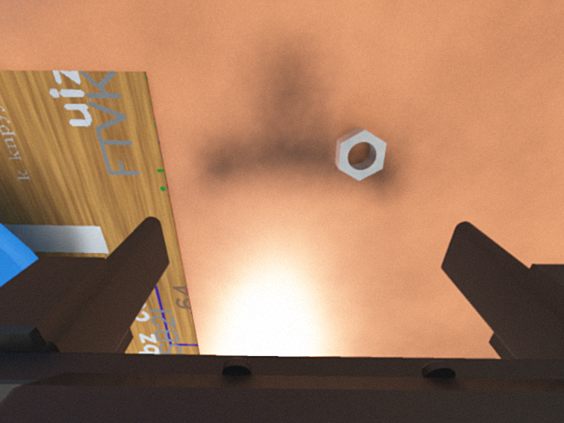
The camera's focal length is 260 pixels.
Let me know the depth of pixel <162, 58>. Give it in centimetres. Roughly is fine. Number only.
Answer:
11
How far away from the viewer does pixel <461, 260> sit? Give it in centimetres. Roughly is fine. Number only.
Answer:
9
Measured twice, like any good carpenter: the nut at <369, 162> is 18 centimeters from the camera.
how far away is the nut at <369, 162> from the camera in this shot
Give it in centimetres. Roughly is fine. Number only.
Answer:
18
